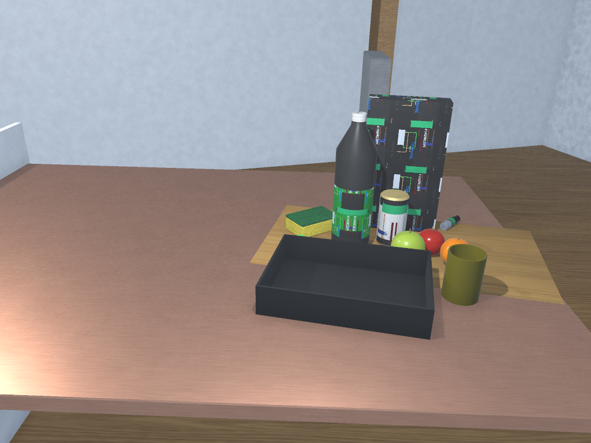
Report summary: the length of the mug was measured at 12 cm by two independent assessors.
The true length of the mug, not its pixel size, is 12 cm.
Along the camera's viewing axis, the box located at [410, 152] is 118.7 cm out.
